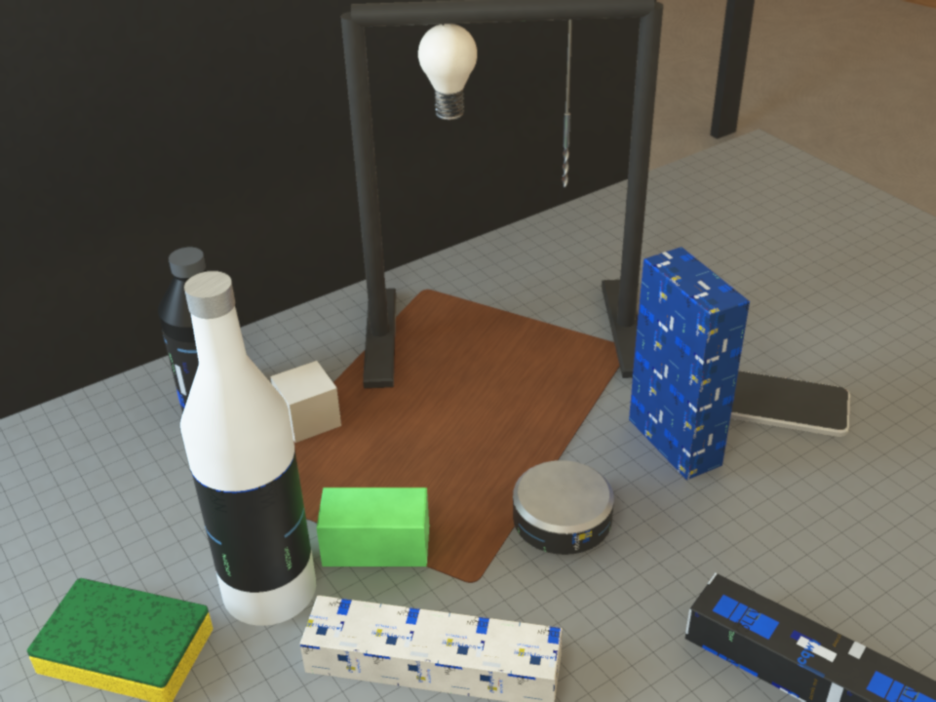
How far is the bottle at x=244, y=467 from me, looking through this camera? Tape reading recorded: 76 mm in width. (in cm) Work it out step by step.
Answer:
Physical size = 7.6 cm (your figure)
Edges: (189, 460), (291, 435)
Size in the image = √((291 − 189)² + (460 − 435)²) = 105 px
Focal length ≈ 1100 px
Distance from the camera = focal length × physical size ÷ size in the image = 1100 × 7.6 ÷ 105 = 79.6 cm
